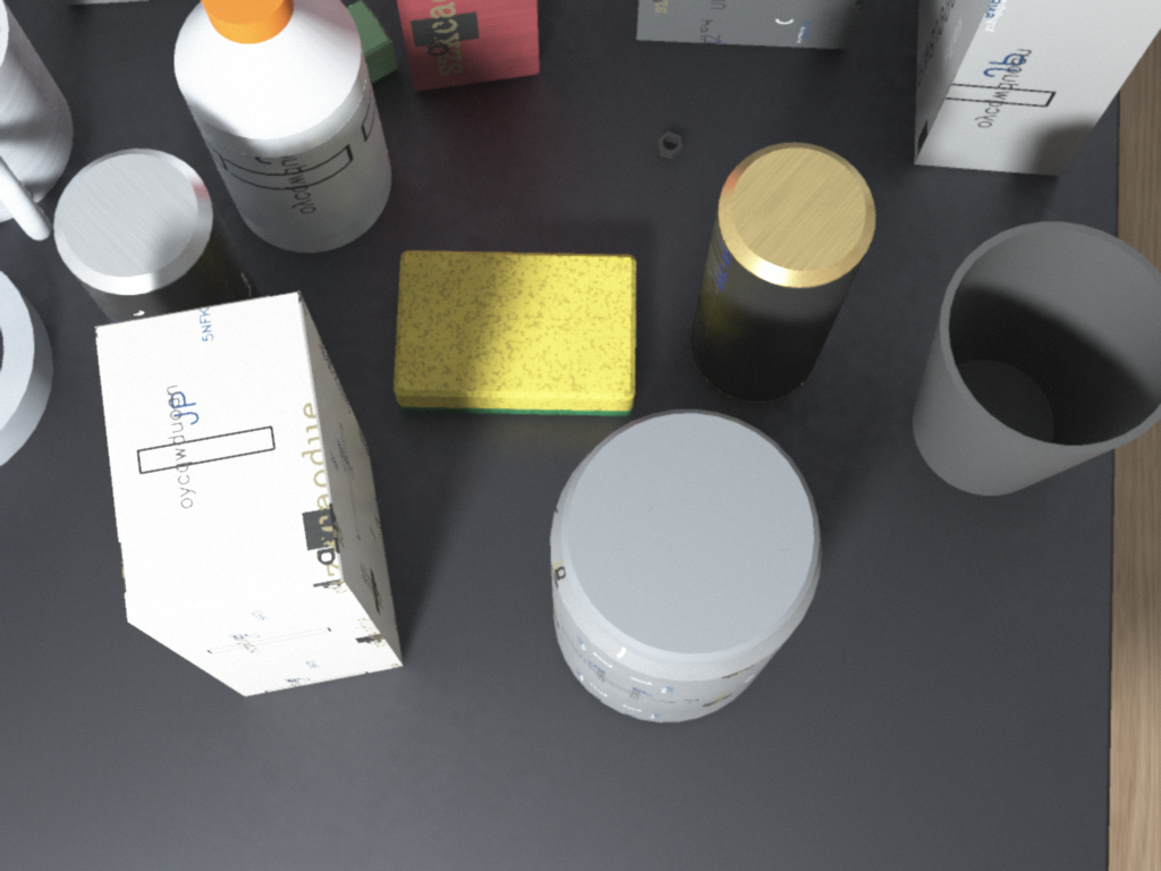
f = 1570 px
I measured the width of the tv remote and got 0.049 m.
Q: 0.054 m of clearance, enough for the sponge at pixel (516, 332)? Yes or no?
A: no
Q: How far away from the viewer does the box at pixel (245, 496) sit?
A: 0.459 m
